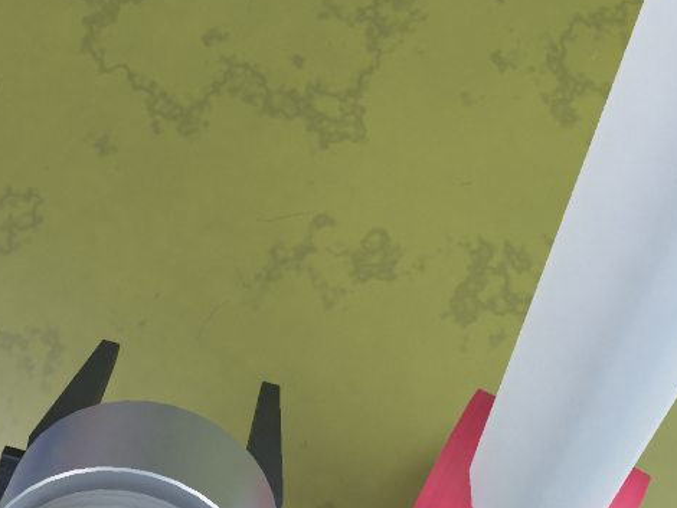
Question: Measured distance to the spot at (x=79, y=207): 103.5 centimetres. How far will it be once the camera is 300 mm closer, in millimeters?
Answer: 735 mm

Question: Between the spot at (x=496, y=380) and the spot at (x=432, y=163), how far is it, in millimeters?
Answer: ~143 mm

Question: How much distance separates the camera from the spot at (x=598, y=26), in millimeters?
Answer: ~1052 mm

